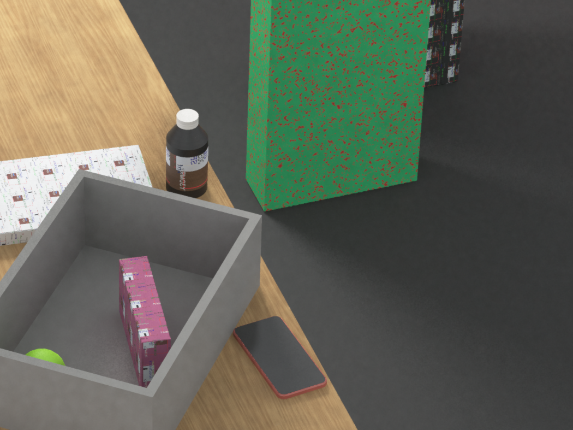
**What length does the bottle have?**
0.13 m

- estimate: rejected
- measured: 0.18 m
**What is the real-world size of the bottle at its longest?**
0.18 m

